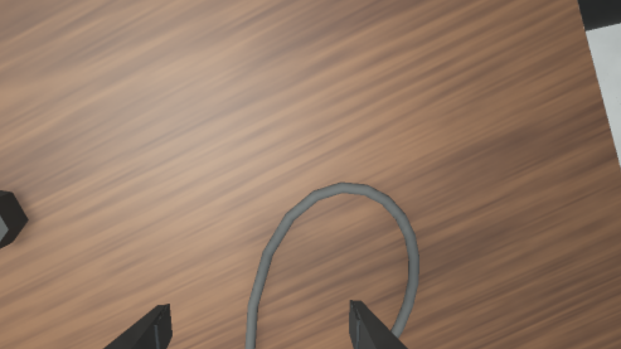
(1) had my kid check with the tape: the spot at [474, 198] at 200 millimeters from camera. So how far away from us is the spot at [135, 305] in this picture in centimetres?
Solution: The camera is 19.5 cm from the spot at [135, 305].
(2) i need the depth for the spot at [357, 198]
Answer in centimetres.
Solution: That's 19.4 cm.
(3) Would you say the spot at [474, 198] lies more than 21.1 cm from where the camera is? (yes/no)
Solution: no
